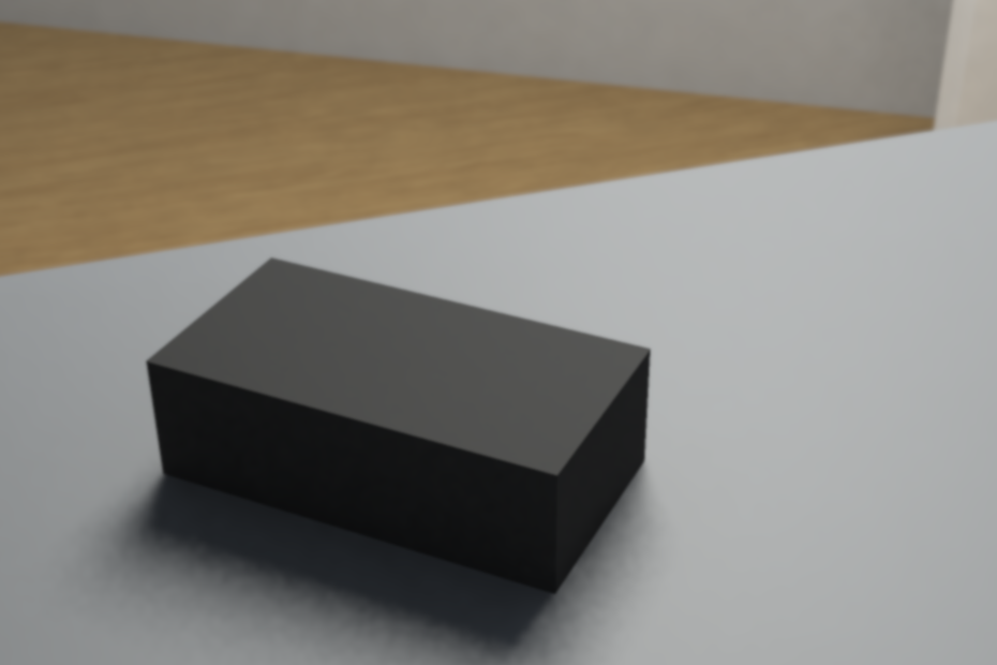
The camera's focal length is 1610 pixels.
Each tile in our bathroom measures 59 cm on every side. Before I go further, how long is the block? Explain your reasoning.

Distance ~ 25.9 cm
Endpoints: (146, 361), (632, 478)
Apparent size = sqrt((632 - 146)**2 + (478 - 361)**2) = 500 px
True size = distance * apparent size / focal length = 25.9 * 500 / 1610 = 8.0 cm
